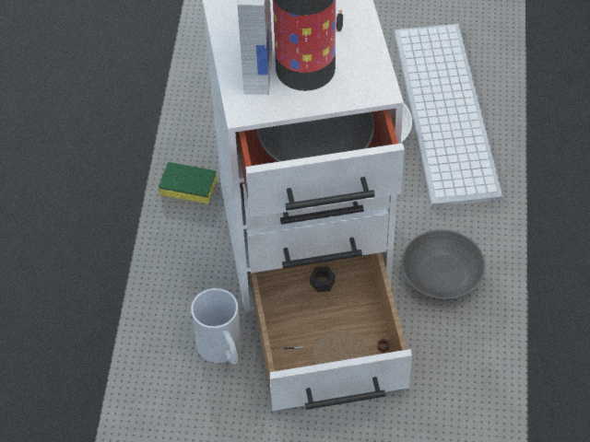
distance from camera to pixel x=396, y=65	2.7 metres
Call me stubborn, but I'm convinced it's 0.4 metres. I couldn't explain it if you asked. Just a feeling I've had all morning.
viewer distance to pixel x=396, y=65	2.7 metres
